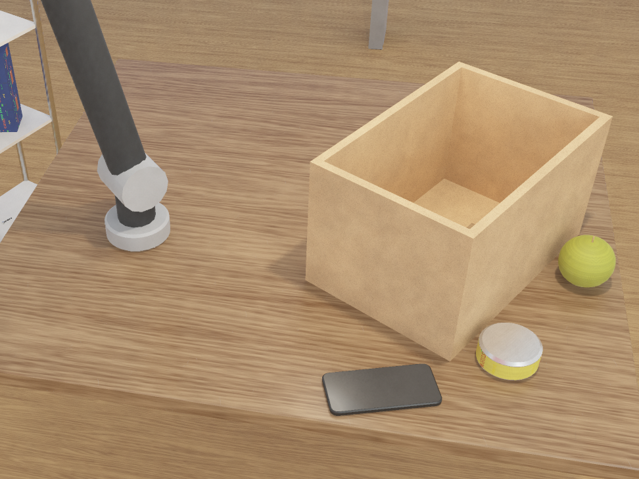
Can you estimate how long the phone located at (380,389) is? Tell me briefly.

15 cm, roughly.

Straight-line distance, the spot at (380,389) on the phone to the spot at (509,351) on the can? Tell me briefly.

Roughly 18 cm.

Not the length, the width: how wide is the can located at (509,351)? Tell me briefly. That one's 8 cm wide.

According to the information above, 8 cm.

